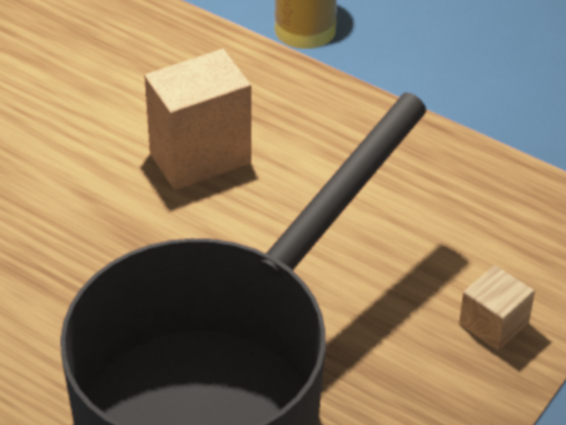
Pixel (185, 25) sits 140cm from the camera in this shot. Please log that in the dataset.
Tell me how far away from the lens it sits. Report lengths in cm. 140cm
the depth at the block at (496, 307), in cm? 113cm
